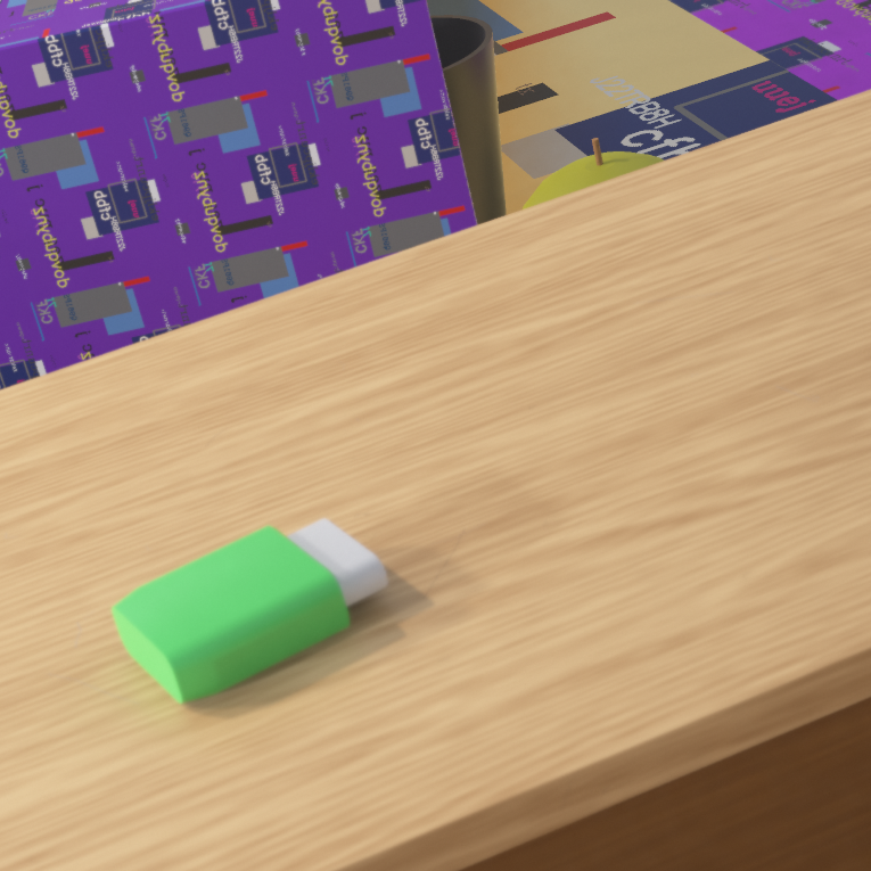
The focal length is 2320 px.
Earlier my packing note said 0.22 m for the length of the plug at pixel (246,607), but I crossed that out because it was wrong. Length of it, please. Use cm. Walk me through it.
Distance from the camera ≈ 42.5 cm
Edge pixels: (137, 660), (363, 547)
Size in the image = √((363 - 137)² + (660 - 547)²) = 253 px
Real size = distance from the camera × size in the image / focal length = 42.5 × 253 / 2320 = 4.6 cm
